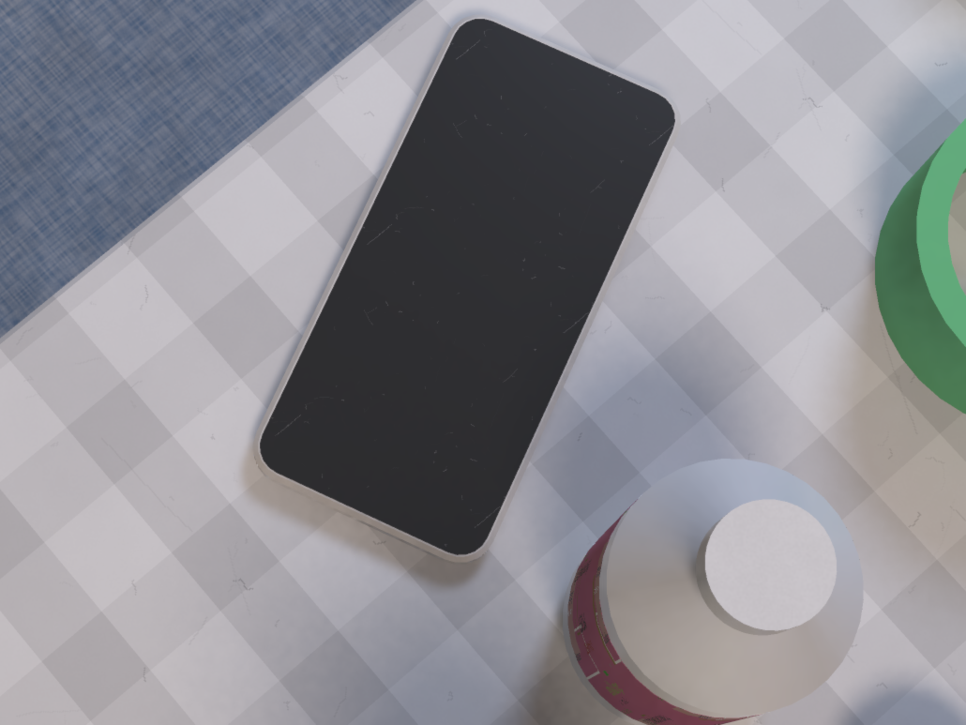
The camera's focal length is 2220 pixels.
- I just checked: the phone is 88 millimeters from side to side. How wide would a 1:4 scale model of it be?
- 22 millimeters
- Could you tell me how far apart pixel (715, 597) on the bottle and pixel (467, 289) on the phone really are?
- 209 millimeters
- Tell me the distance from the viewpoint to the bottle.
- 586 millimeters
